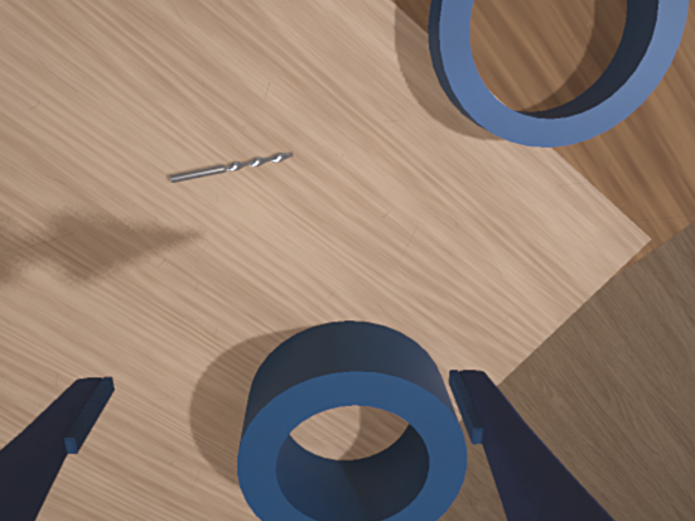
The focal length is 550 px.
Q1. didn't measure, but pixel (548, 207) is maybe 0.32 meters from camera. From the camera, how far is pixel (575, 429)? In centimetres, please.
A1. 146.9

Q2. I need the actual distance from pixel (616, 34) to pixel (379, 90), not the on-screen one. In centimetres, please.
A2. 10.9

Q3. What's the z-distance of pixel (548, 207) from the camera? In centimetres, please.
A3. 27.6

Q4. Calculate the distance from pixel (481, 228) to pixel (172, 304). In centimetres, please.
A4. 16.4

